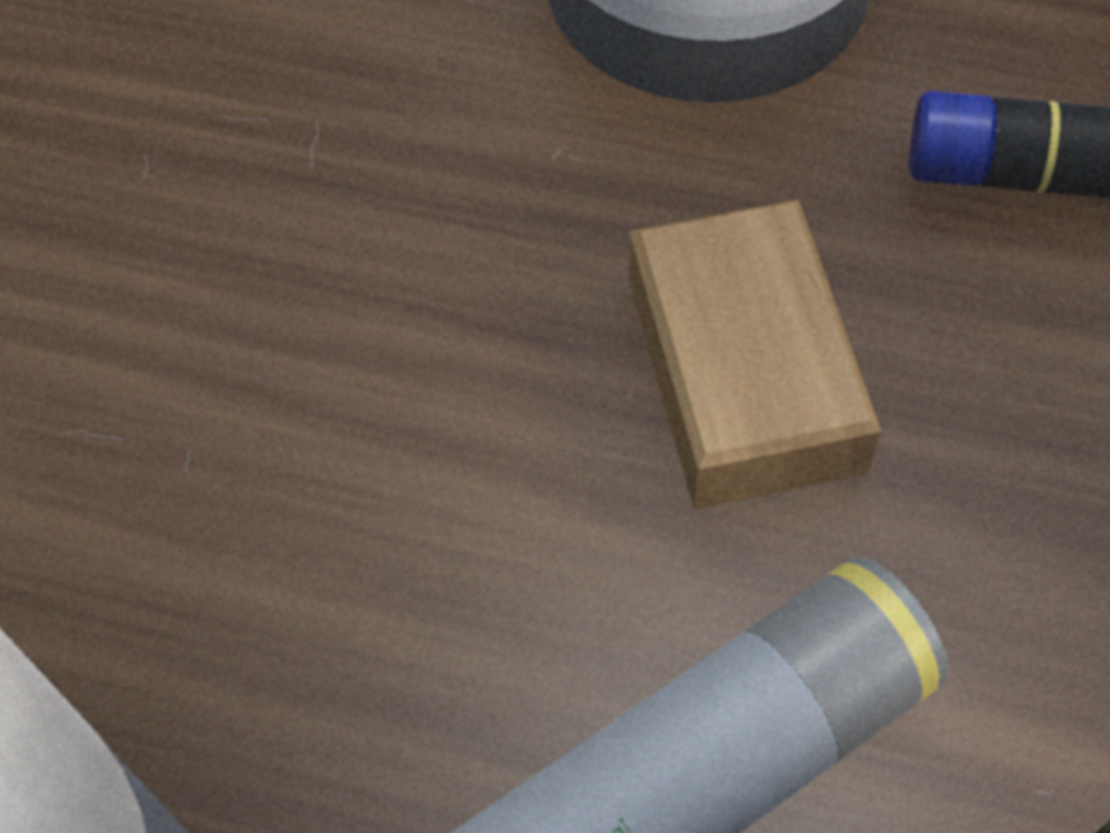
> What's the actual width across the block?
1.1 inches
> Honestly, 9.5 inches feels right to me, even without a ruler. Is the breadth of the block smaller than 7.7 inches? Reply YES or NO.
YES
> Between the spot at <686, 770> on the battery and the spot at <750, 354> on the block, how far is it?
2.5 inches
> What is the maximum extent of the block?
1.7 inches
